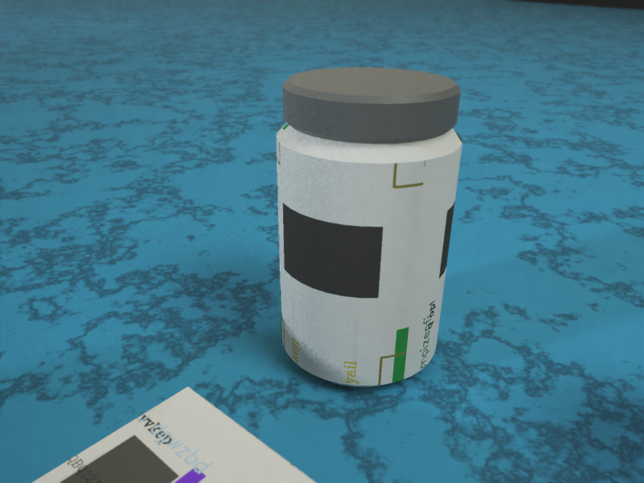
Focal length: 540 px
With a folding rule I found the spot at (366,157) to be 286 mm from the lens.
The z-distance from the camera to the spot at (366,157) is 286 mm.
